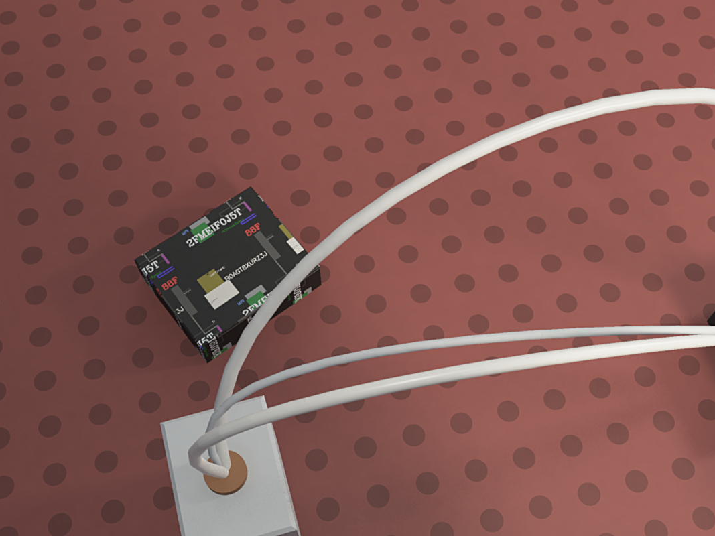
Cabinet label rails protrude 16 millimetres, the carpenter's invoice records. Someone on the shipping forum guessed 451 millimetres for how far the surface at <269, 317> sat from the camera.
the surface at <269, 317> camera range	400 millimetres
